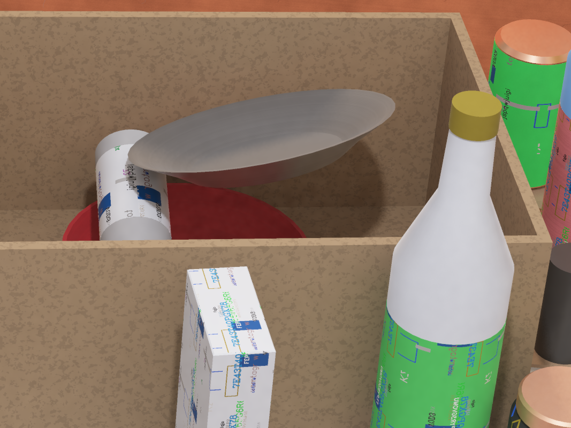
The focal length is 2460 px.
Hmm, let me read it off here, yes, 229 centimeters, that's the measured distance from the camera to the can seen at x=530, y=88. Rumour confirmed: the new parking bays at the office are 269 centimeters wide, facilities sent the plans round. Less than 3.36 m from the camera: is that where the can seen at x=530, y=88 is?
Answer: Yep
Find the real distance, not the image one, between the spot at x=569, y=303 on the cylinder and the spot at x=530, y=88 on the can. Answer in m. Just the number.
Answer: 0.28
